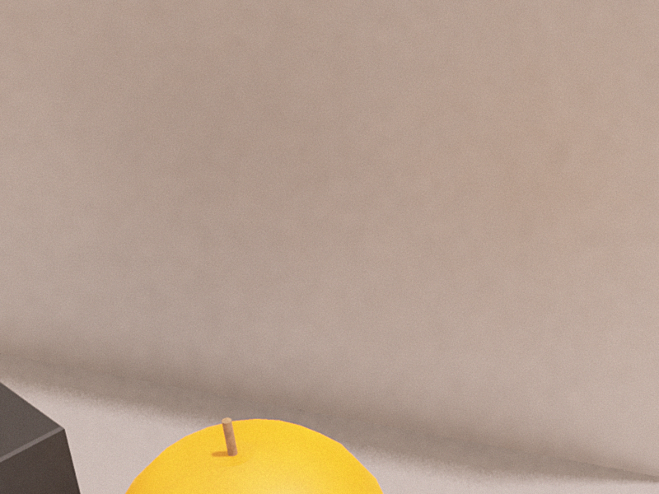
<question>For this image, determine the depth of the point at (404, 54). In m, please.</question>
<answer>about 0.534m</answer>
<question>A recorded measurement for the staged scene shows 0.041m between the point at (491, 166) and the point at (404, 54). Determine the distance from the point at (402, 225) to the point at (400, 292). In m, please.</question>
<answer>about 0.025m</answer>
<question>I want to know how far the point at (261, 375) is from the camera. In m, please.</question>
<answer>about 0.631m</answer>
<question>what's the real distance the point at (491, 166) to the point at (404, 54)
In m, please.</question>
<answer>0.041m</answer>
